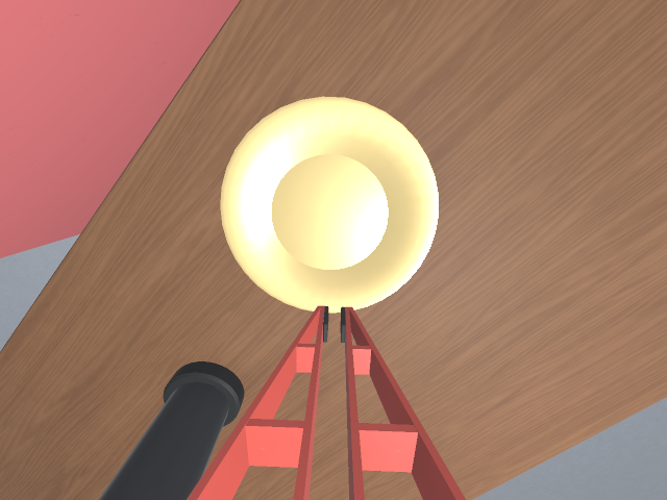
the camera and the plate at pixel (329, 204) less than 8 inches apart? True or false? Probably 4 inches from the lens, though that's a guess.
false
